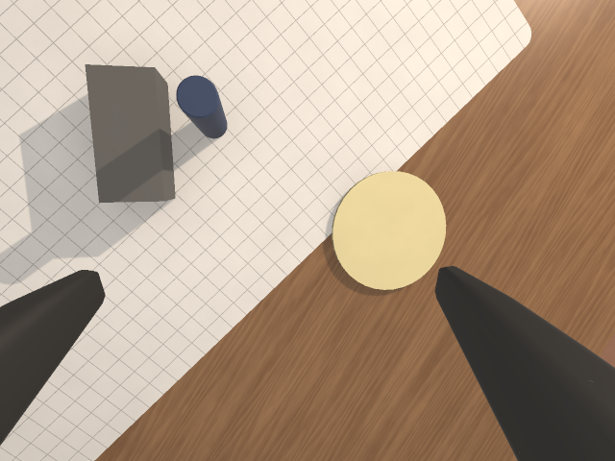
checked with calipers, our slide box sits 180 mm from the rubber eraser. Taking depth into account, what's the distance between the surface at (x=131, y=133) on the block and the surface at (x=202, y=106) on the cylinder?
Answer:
Close to 68 mm.
